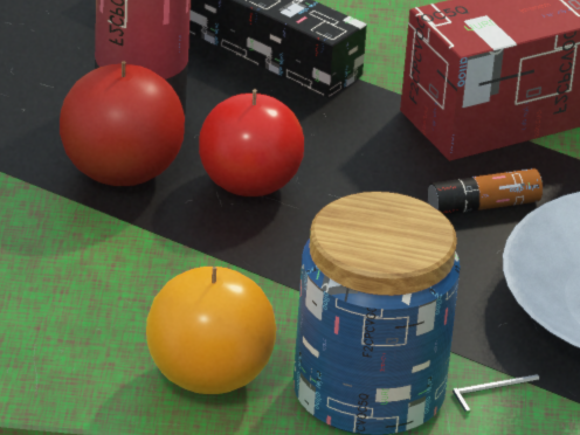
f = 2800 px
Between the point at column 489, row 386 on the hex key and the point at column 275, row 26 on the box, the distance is 0.4 metres.
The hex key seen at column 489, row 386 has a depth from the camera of 1.6 metres.
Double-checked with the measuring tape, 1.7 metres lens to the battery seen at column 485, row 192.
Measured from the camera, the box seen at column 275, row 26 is 1.8 metres away.
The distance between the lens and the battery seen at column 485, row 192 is 1.7 metres.
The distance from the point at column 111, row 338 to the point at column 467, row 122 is 0.3 metres.
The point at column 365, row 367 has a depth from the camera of 1.5 metres.
